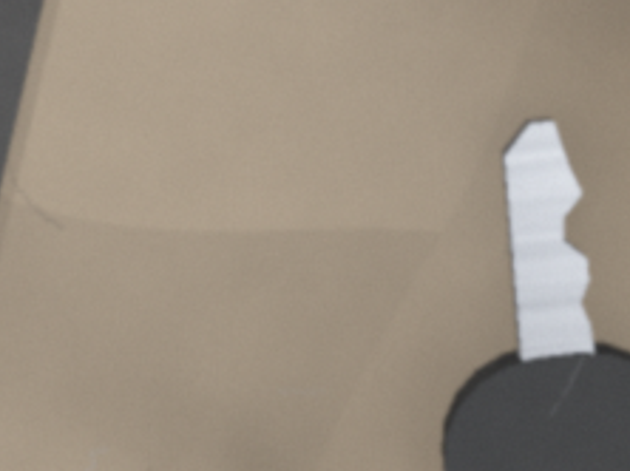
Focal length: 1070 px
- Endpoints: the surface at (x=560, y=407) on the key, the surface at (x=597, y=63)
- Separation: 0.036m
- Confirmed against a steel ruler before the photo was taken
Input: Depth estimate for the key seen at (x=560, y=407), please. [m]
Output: 0.112m
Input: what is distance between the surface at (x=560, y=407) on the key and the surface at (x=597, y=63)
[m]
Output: 0.036m
